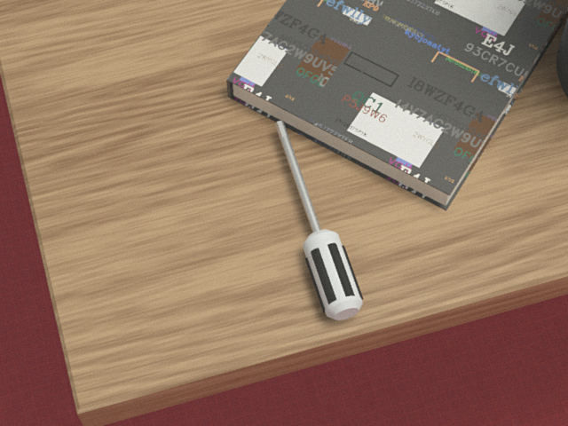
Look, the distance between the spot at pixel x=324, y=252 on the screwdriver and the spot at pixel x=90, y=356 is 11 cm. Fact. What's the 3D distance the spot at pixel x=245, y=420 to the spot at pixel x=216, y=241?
I get 61.2 cm.
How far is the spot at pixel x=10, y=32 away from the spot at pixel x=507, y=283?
I get 27 cm.
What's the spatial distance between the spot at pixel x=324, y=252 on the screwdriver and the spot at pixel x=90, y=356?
I get 11 cm.
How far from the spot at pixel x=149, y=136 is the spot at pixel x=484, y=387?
I get 65.4 cm.
